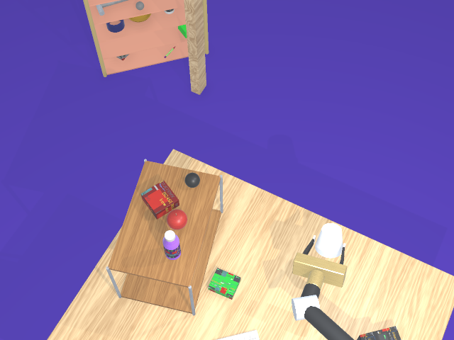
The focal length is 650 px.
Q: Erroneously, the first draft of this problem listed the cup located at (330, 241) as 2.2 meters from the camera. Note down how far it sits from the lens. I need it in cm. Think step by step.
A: True span ≈ 7.5 cm
Edges: (317, 240), (342, 240)
Span in pixels = 342 - 317 = 25 px
Depth = focal length × true span / span in pixels = 650 × 7.5 / 25 = 195.0 cm
